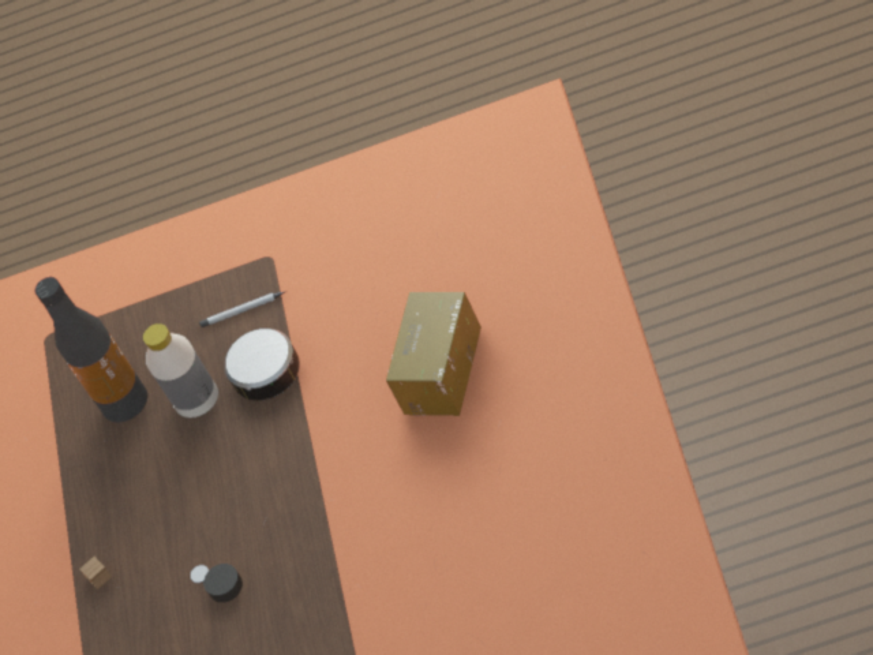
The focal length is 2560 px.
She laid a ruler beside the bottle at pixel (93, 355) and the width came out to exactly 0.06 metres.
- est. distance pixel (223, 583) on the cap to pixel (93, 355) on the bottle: 0.34 metres
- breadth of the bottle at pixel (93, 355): 0.06 metres
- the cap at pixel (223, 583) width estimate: 0.04 metres
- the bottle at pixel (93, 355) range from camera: 3.14 metres
